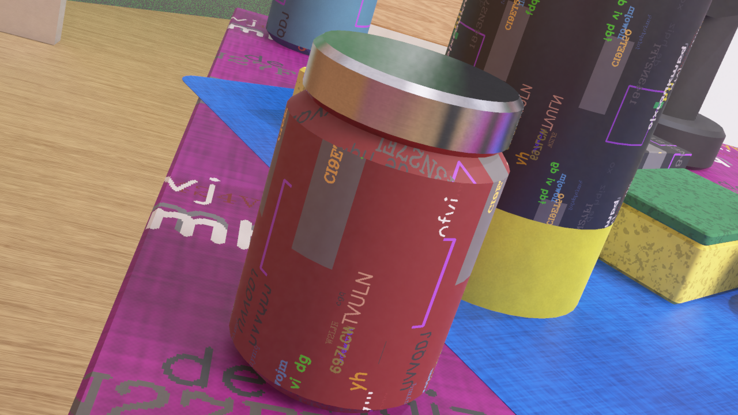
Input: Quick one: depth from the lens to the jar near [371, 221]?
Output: ~196mm
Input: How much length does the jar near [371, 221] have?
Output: ~105mm
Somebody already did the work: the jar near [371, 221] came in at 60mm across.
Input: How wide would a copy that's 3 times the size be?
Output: 180mm
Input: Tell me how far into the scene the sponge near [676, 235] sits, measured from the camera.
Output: ~371mm
